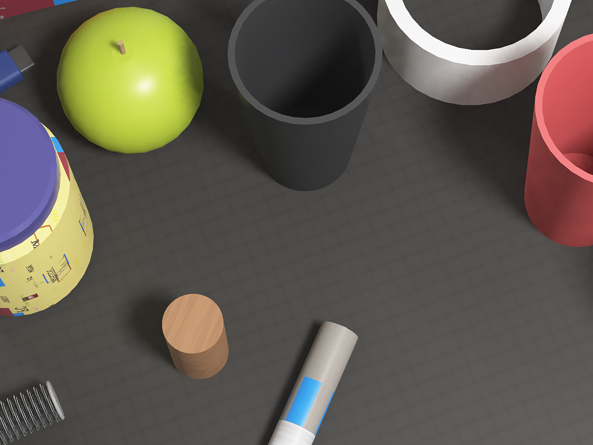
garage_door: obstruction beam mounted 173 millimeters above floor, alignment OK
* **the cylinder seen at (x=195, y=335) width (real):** 26 millimeters.
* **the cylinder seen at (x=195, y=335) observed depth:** 686 millimeters.
